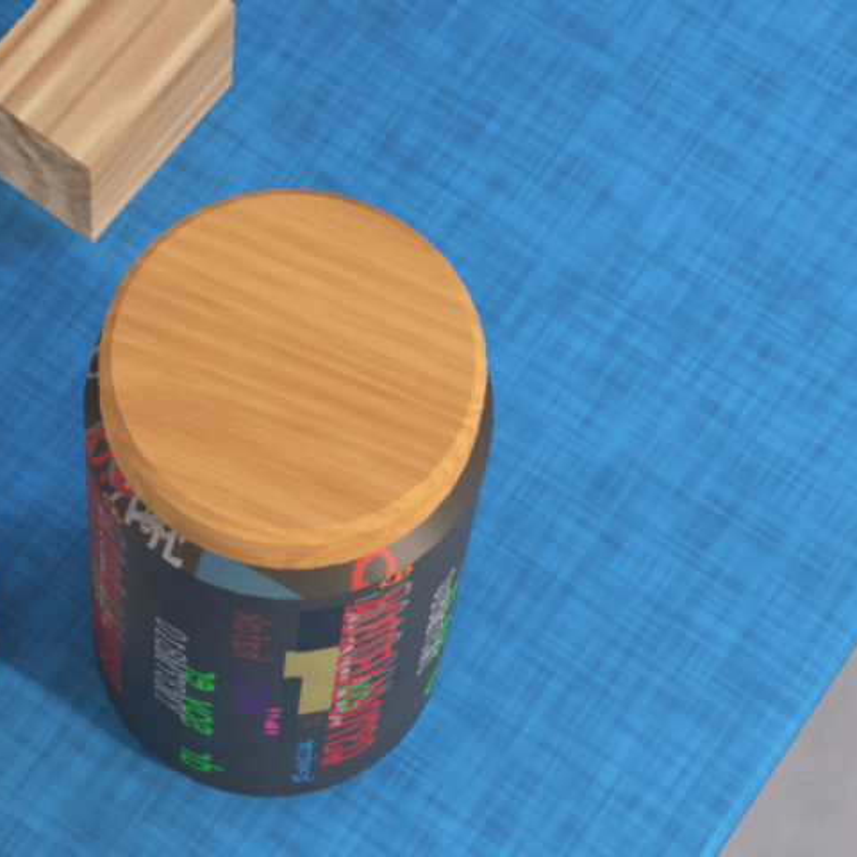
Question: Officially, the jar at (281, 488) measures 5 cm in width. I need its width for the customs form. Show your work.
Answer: True span ≈ 5.0 cm (given)
No estimate is needed, so the answer is 5.0 cm.
